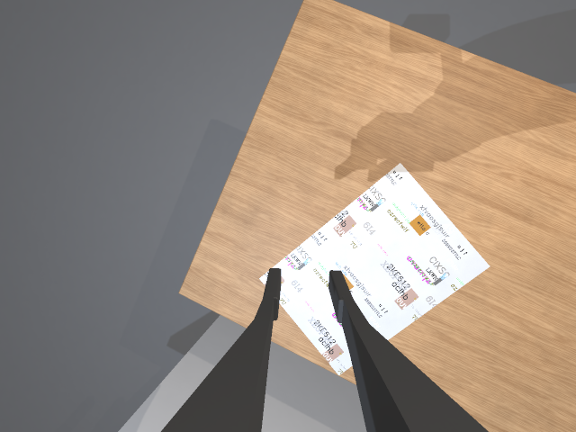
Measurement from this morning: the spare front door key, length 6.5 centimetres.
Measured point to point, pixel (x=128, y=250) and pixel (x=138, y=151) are 51.3 centimetres apart.
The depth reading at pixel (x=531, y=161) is 38.3 centimetres.
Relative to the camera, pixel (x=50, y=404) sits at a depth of 145.3 centimetres.
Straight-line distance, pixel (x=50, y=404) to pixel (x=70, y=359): 30.4 centimetres.
